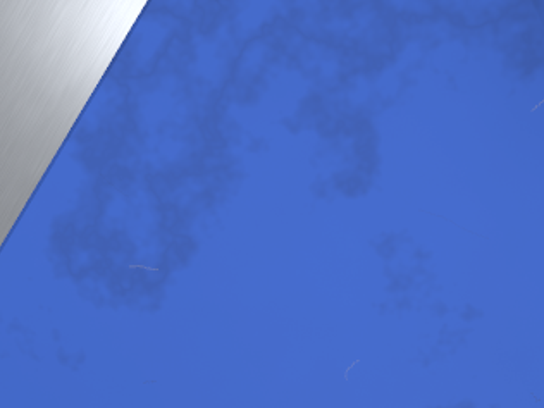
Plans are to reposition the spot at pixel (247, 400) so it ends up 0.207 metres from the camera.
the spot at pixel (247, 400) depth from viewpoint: 0.196 metres
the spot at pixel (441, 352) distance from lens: 0.191 metres
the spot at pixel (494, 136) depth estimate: 0.185 metres
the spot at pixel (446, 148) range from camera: 0.186 metres
